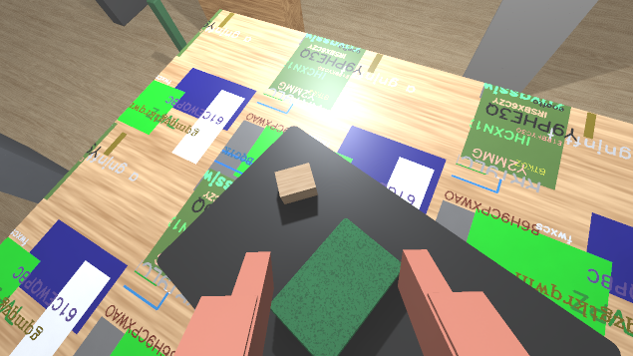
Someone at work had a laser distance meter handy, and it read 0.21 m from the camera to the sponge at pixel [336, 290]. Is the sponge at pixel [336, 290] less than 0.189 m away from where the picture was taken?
no
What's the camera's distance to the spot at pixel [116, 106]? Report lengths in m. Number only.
1.525
